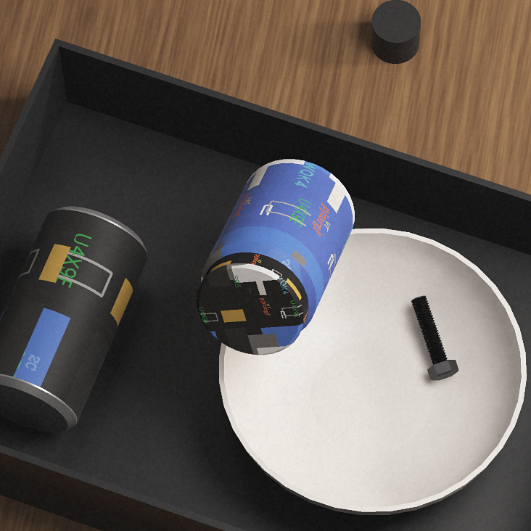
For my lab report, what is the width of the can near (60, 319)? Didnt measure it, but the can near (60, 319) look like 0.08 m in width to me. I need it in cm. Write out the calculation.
Distance from the camera ≈ 186.6 cm
Edges: (10, 296), (112, 340)
Apparent size = √((112 − 10)² + (340 − 296)²) = 111 px
Focal length ≈ 3170 px
True size = distance from the camera × apparent size ÷ focal length = 186.6 × 111 ÷ 3170 = 6.5 cm
